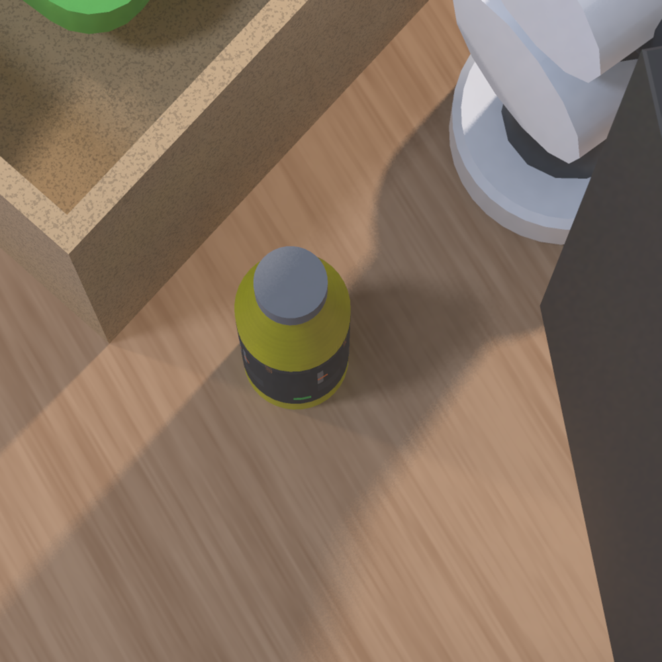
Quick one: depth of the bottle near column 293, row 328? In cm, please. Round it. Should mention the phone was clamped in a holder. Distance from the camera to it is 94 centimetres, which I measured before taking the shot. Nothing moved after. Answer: 94 centimetres.
